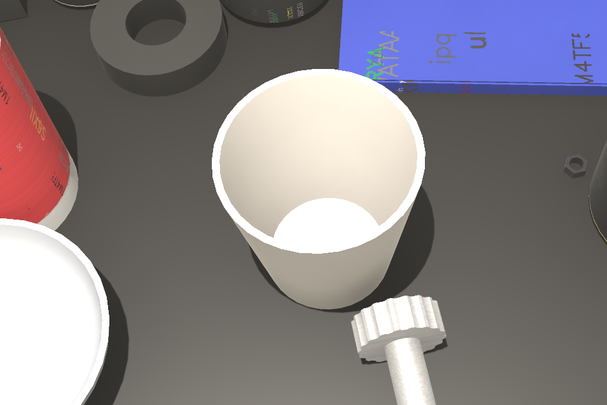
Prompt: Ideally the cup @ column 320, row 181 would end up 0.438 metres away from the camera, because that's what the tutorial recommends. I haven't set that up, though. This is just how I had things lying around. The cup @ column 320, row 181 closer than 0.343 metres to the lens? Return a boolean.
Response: false

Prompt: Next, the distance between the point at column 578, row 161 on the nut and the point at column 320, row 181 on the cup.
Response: 0.125 metres

